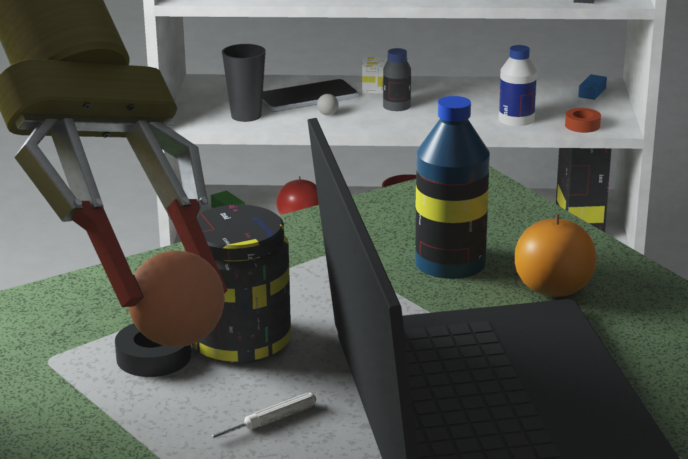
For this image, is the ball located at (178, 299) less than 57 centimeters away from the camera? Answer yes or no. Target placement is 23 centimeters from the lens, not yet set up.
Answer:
No
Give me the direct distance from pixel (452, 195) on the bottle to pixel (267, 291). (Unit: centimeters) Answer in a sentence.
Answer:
Measured point to point, pixel (452, 195) on the bottle and pixel (267, 291) are 22 centimeters apart.
